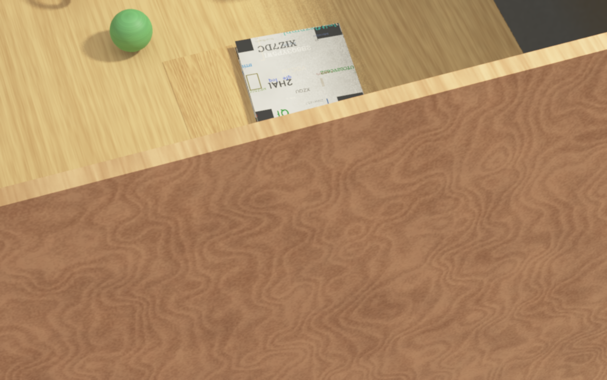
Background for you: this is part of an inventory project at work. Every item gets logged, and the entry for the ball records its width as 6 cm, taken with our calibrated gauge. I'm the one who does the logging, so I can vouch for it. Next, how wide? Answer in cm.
6 cm
